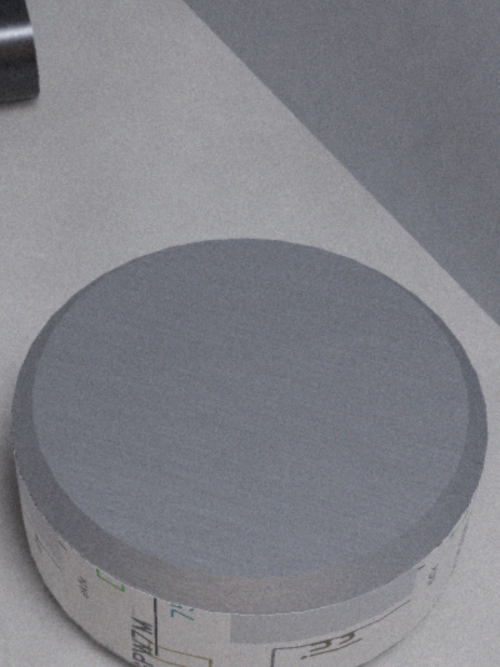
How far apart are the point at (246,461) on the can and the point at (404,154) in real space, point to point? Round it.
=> around 10 cm
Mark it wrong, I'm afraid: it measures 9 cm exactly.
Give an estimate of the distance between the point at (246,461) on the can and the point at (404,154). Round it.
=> 9 cm
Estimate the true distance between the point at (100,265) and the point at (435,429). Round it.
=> around 9 cm
